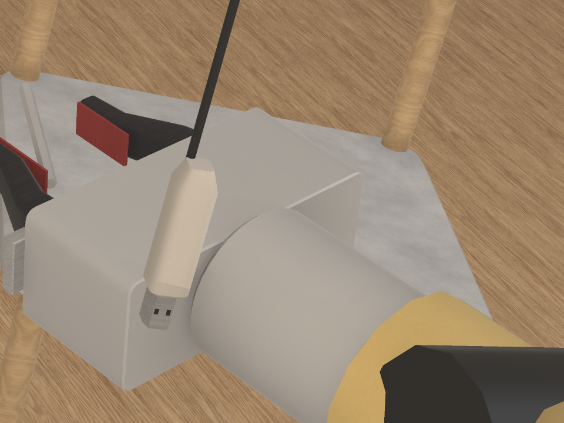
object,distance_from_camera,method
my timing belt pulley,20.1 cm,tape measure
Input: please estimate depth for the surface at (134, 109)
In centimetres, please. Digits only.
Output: 216.1
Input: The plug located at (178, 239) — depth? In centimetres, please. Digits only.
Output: 61.5
